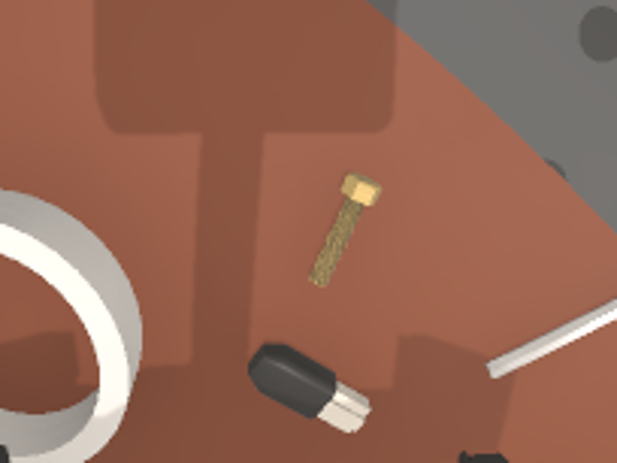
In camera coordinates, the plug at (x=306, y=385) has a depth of 196 mm.
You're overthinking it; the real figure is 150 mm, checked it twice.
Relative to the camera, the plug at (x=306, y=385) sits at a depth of 150 mm.
